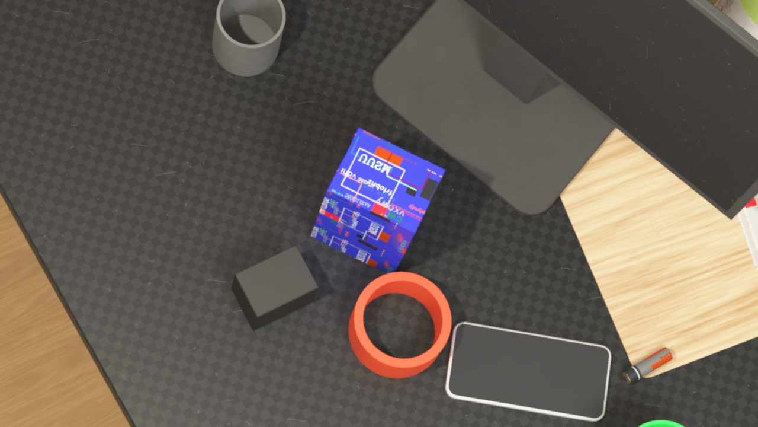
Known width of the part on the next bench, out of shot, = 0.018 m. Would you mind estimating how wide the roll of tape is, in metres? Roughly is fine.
0.1
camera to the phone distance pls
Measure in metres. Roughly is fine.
2.2
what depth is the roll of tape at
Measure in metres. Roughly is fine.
2.2
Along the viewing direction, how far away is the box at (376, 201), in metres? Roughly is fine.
2
